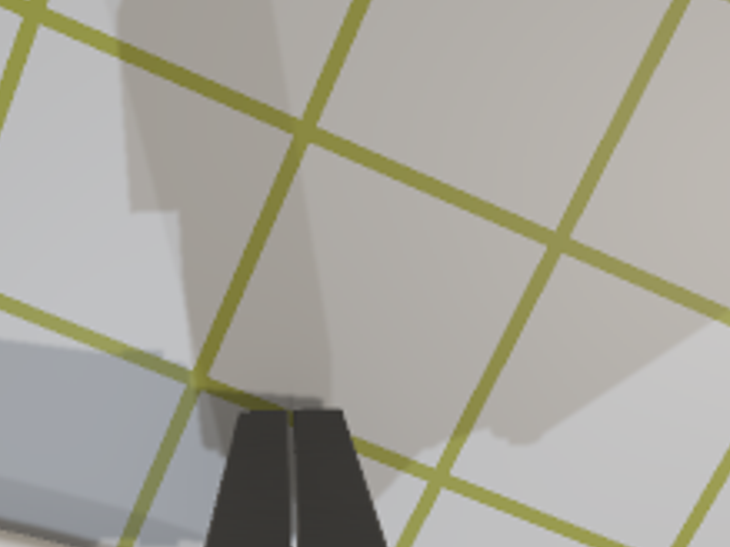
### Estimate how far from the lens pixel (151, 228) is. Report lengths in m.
0.109 m

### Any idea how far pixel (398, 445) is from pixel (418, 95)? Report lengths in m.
0.052 m

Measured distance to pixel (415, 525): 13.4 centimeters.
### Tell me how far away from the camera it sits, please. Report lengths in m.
0.134 m

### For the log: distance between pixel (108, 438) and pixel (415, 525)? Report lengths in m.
0.053 m

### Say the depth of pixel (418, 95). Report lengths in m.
0.118 m

